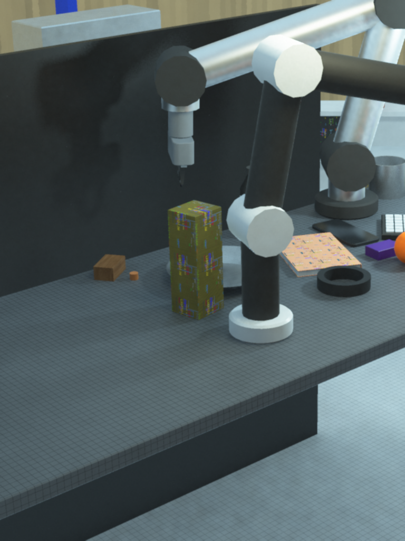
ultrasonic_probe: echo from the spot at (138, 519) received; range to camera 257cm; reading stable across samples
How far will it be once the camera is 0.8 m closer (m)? That comes to 1.77 m.
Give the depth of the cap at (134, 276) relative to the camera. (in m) Seen from the camera, the cap at (134, 276) lies at a depth of 1.9 m.
